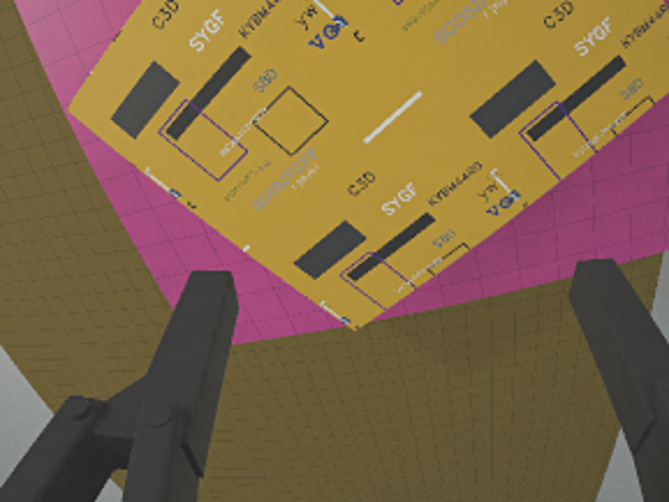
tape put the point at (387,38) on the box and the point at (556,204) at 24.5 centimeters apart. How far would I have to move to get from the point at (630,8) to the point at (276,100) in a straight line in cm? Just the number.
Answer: 21.7
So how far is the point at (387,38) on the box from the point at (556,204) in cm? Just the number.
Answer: 24.5
